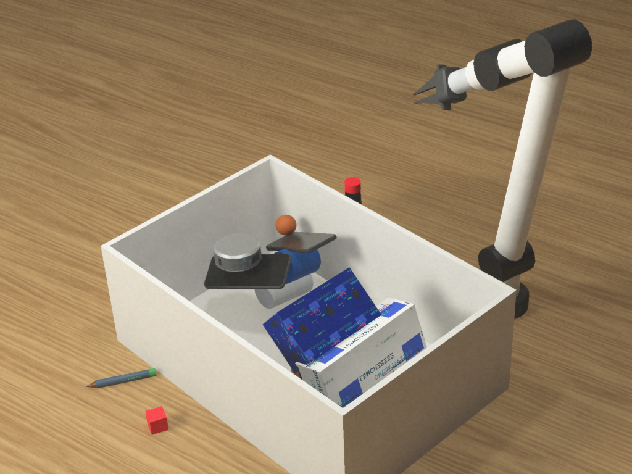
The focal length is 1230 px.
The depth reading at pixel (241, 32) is 3.25 metres.
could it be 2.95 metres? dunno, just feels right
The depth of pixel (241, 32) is 3.25 metres.
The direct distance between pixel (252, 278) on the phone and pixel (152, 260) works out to 0.19 metres.
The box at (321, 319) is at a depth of 1.98 metres.
